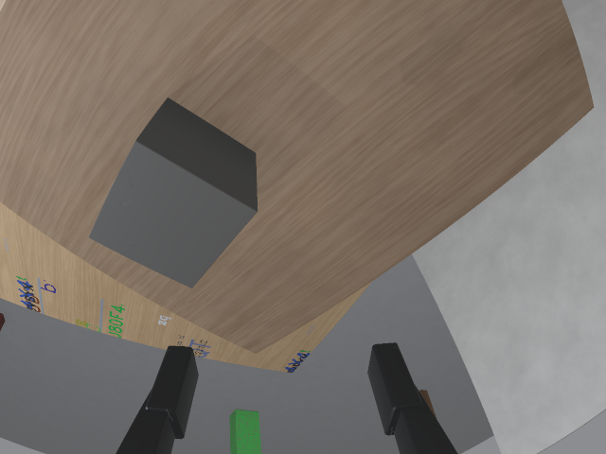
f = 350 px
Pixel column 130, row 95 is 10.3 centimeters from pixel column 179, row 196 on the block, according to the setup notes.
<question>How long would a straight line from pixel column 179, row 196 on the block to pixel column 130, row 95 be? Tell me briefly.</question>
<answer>I get 10.3 centimeters.</answer>
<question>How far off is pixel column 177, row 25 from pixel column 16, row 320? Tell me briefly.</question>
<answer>Straight line: 231.7 centimeters.</answer>
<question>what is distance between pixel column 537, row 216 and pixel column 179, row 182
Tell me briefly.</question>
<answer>73.5 centimeters</answer>
